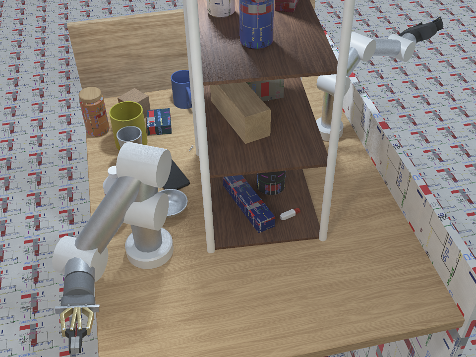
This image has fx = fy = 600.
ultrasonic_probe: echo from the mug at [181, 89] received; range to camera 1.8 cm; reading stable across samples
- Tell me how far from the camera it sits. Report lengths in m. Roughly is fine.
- 1.8 cm can't be right. It looks like about 1.8 m.
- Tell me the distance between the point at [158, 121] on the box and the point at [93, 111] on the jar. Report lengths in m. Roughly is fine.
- 0.2 m
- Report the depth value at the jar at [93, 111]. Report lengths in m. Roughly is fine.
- 1.7 m
